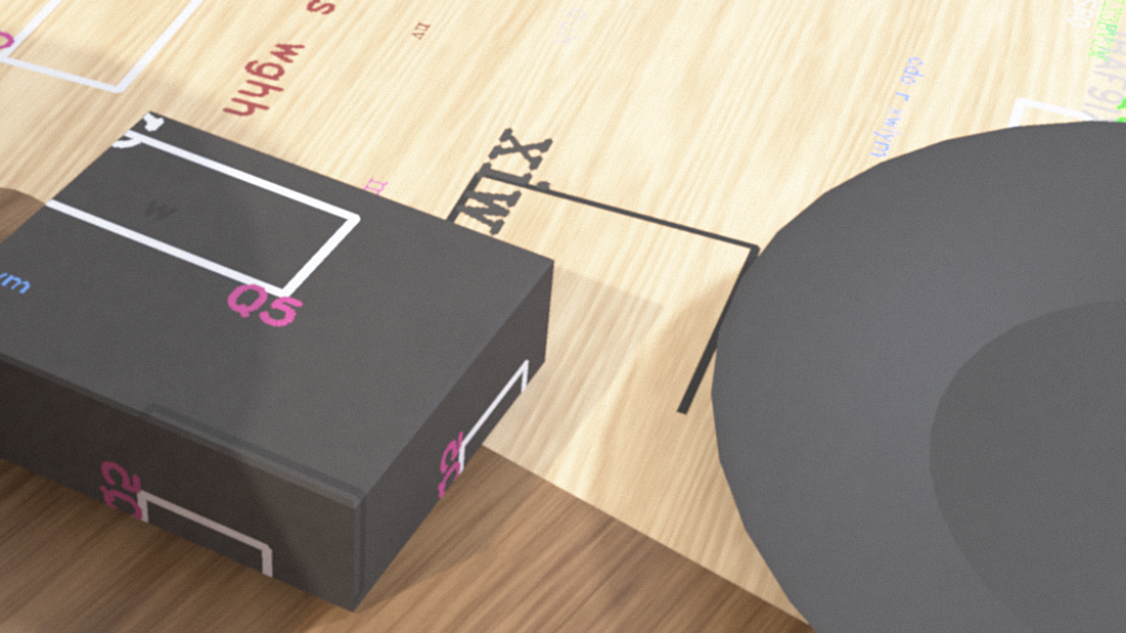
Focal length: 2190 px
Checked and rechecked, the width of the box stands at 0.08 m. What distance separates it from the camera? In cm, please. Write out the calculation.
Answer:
Real size = 8.0 cm (from the question)
Edges: (6, 239), (478, 447)
Apparent size = √((478 - 6)² + (447 - 239)²) = 516 px
Distance from the camera = focal length · real size / apparent size = 2190 · 8.0 / 516 = 34.0 cm
